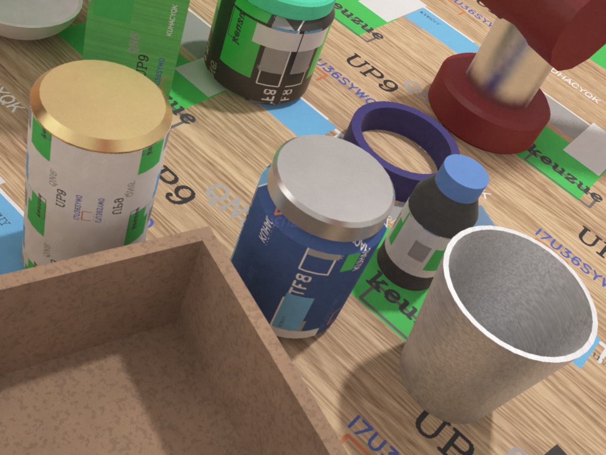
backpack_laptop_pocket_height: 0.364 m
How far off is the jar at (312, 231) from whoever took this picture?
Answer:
Approx. 0.368 m.
